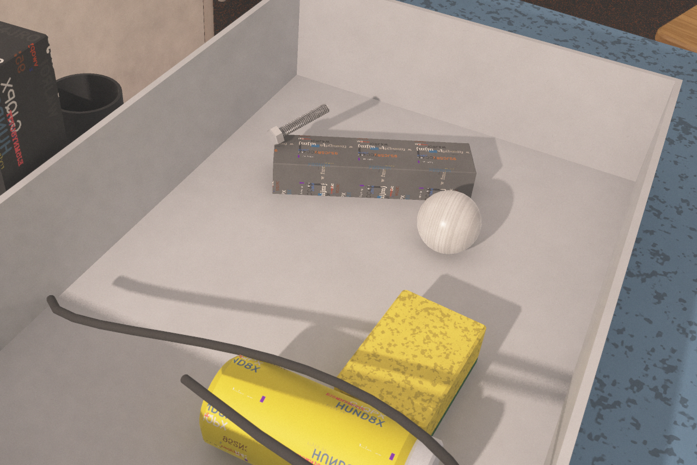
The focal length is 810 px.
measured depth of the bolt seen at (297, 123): 75.7 cm
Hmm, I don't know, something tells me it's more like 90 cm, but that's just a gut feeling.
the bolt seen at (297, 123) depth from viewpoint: 75.7 cm
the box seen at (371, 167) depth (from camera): 74.3 cm
